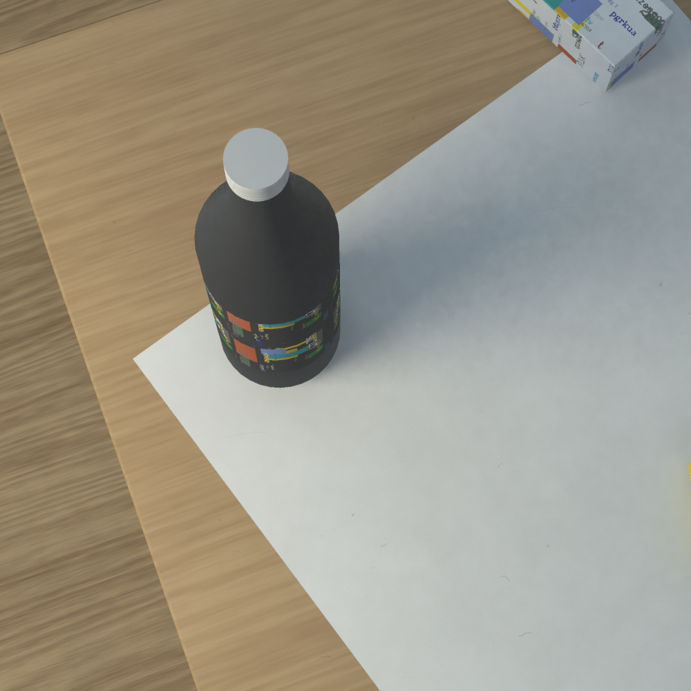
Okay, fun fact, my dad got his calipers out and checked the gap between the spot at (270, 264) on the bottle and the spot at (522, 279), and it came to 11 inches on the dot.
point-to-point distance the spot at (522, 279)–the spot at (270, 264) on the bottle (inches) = 11
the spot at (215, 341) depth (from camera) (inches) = 44
